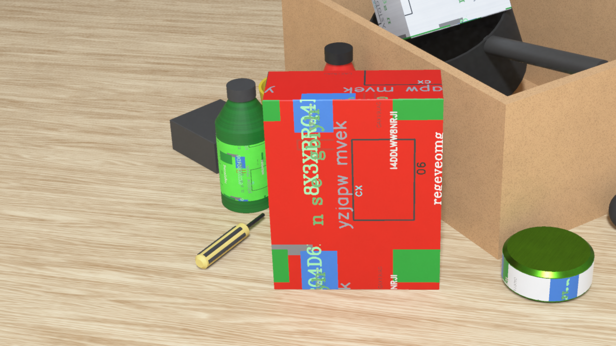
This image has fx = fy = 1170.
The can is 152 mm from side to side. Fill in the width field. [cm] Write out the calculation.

Physical size = 15.2 cm (as stated)
No estimate is needed, so the answer is 15.2 cm.
